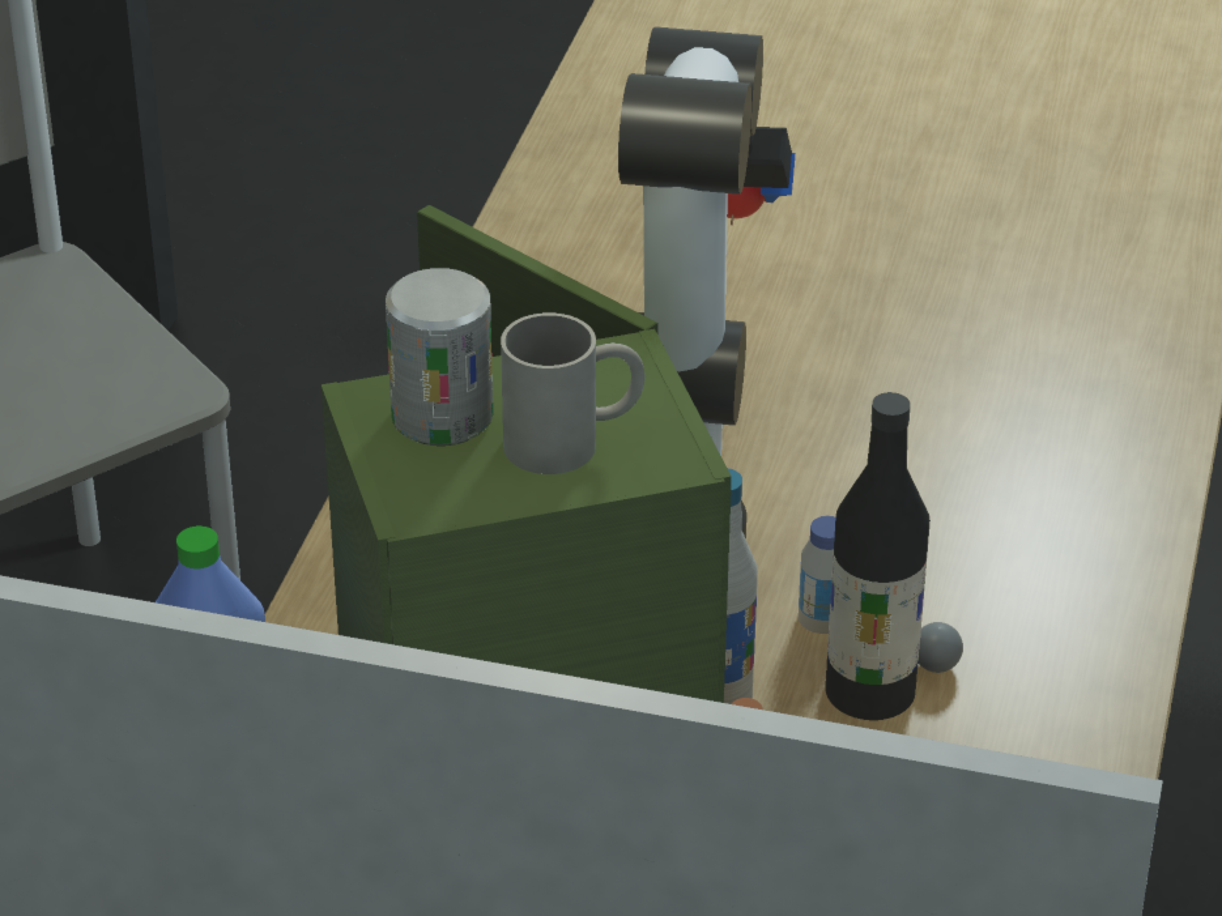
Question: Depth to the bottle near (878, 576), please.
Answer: roughly 8.1 ft

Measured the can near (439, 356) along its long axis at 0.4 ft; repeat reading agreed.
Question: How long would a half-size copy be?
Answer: 0.2 ft

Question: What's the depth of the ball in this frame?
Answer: roughly 8.2 ft

